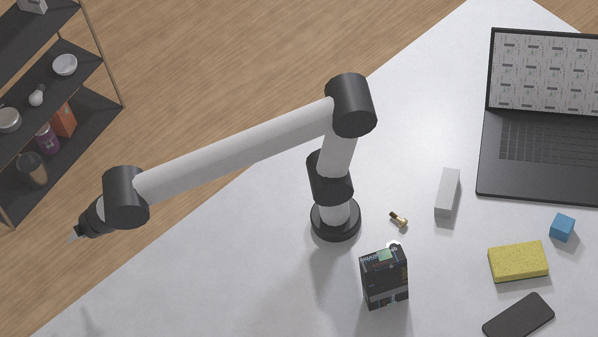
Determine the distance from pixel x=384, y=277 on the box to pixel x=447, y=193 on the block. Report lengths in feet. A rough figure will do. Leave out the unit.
1
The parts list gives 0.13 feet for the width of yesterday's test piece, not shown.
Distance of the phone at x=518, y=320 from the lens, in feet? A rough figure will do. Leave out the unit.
7
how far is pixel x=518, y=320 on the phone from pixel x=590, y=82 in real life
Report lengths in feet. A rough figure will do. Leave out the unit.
2
